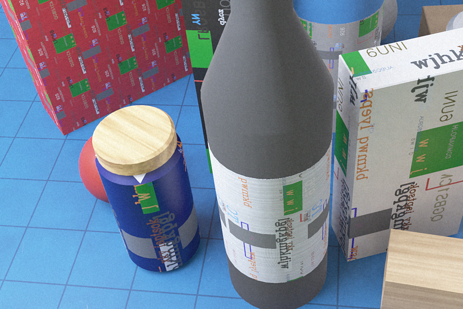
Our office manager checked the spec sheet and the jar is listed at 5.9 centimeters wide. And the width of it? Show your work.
True size: about 5.9 cm (your figure)
Answer: 5.9 cm
